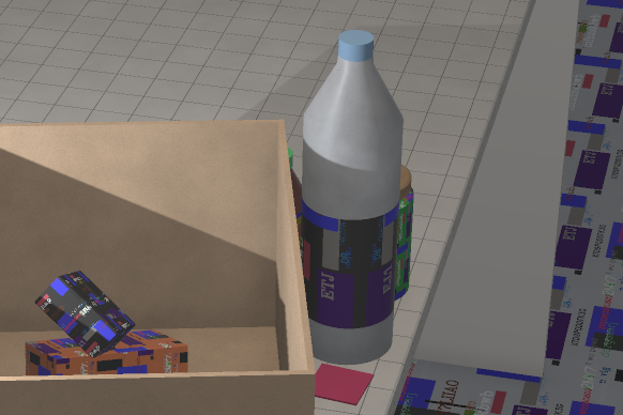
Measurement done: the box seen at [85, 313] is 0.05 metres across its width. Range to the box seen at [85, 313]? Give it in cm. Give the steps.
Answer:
True span = 5.0 cm (from the question)
Edge pixels: (53, 282), (116, 343)
Apparent span = sqrt((116 - 53)**2 + (343 - 282)**2) = 88 px
Focal length ~ 2220 px
Distance = focal length * true span / apparent span = 2220 * 5.0 / 88 = 126.1 cm
